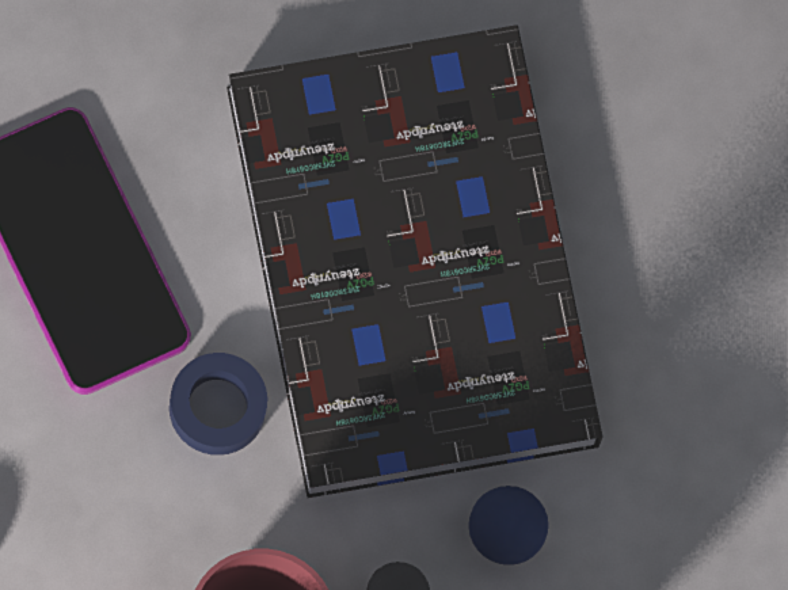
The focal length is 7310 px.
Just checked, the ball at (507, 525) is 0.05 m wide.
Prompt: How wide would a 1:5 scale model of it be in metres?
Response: 0.01

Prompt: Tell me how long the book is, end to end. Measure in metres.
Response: 0.28

